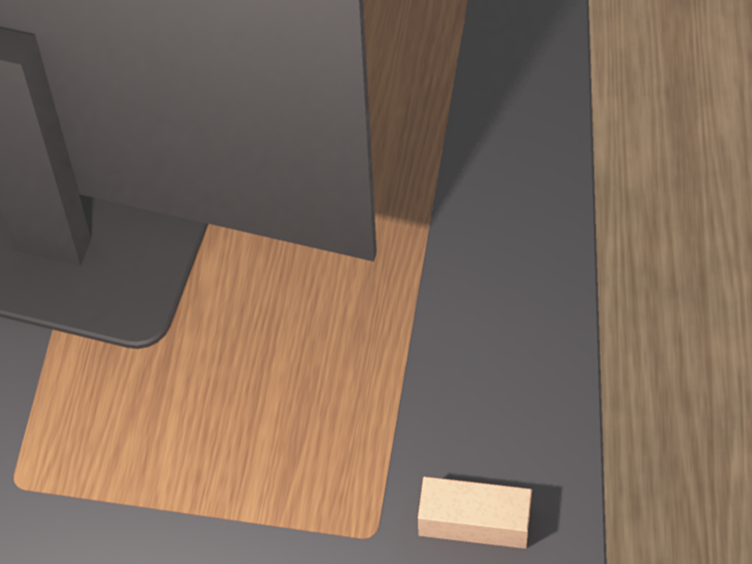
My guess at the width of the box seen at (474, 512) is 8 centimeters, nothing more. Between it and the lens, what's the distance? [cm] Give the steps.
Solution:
Actual span ≈ 4.1 cm
Edge pixels: (471, 541), (477, 484)
Span in the image = √((477 − 471)² + (541 − 484)²) = 57 px
Focal length ≈ 2110 px
Distance = focal length × actual span / span in the image = 2110 × 4.1 / 57 = 151.8 cm
